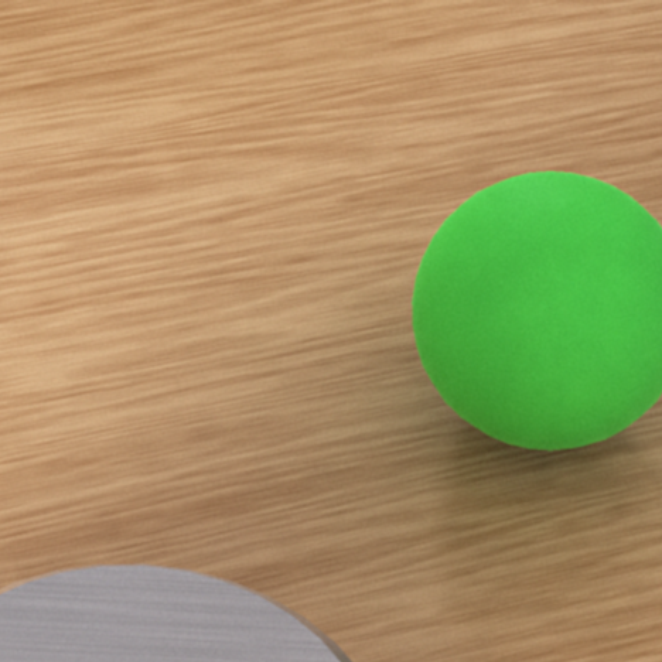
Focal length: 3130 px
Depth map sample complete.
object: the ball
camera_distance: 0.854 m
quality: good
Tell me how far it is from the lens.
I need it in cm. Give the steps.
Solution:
Distance from the camera ≈ 85.4 cm (given)
No estimate is needed, so the answer is 85.4 cm.
